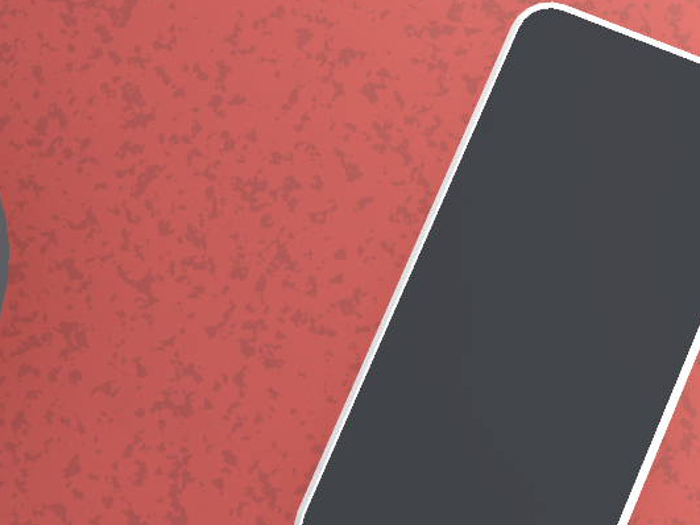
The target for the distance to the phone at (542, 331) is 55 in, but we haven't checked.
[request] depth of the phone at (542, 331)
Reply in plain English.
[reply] 13 in.
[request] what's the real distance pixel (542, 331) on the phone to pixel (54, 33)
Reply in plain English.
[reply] 6 in
